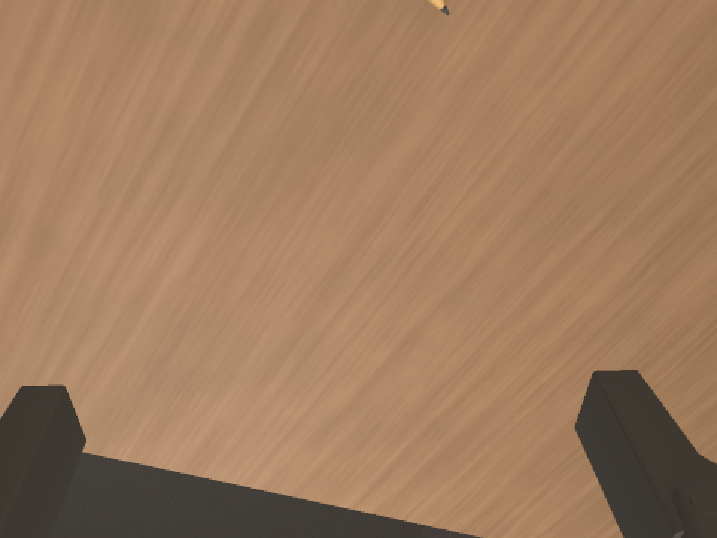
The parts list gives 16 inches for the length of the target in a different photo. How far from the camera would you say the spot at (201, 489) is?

49 inches

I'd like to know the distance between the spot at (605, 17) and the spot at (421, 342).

6 inches

